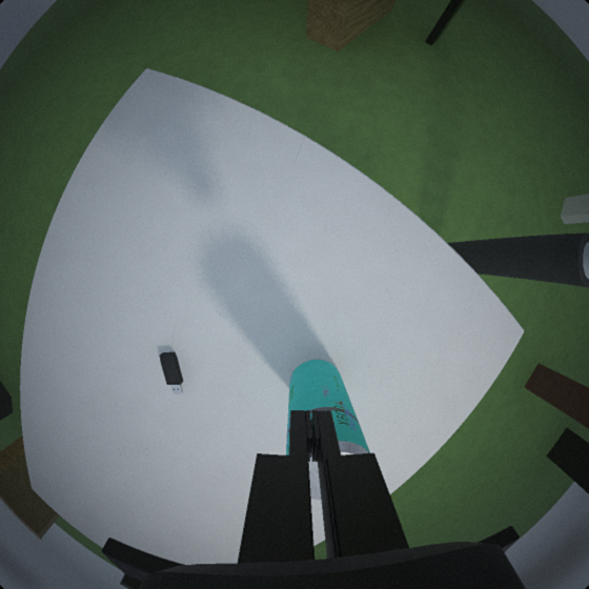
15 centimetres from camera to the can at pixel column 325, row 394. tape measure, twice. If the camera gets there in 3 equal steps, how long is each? 5 centimetres
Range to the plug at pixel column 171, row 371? 20.9 centimetres
